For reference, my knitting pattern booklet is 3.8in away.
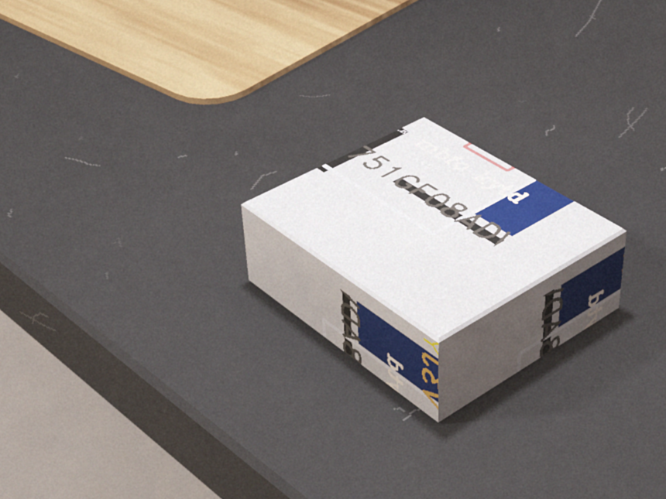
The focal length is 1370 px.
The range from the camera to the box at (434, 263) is 14.3in.
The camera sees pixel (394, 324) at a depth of 13.8in.
